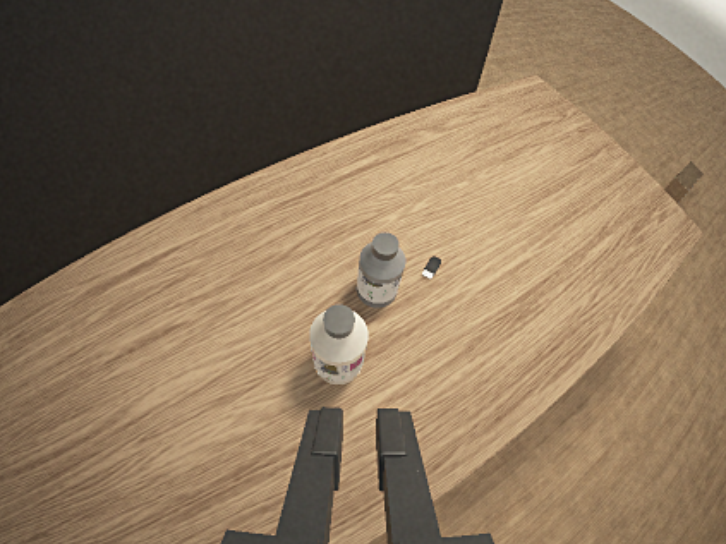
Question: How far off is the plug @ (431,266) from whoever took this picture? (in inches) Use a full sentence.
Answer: The camera sees the plug @ (431,266) at a depth of 22.2 inches.

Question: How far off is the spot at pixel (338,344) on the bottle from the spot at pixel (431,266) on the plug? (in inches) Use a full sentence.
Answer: A string stretched from the spot at pixel (431,266) on the plug to the spot at pixel (338,344) on the bottle would measure 8.8 inches.

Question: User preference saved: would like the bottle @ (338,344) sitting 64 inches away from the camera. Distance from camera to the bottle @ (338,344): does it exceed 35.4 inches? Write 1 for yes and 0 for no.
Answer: 0

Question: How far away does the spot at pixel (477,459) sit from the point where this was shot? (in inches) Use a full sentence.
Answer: The z-distance from the camera to the spot at pixel (477,459) is 17.5 inches.

